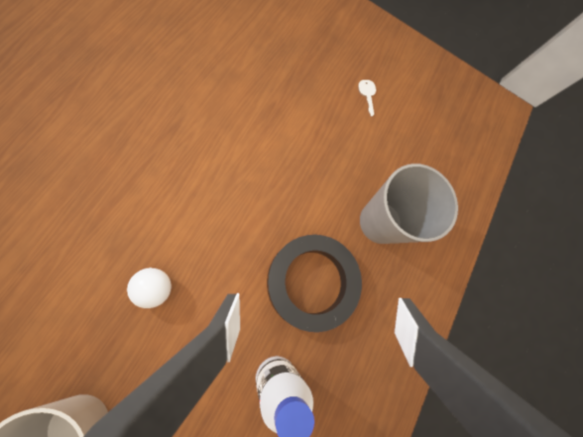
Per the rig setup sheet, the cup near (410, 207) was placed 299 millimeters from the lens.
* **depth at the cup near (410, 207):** 299 millimeters
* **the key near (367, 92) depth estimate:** 348 millimeters
